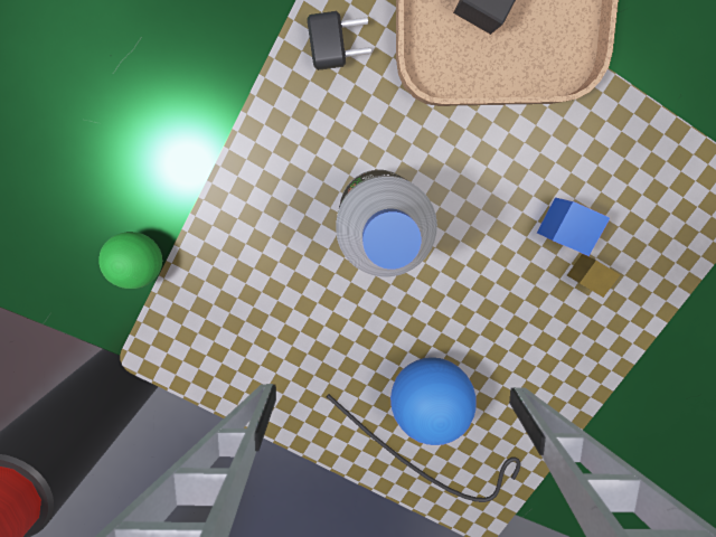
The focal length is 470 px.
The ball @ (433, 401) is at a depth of 336 millimetres.
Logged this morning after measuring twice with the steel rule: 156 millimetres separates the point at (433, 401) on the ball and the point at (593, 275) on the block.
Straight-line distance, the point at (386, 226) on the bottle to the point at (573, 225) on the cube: 174 millimetres.
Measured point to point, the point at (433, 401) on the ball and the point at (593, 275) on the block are 156 millimetres apart.
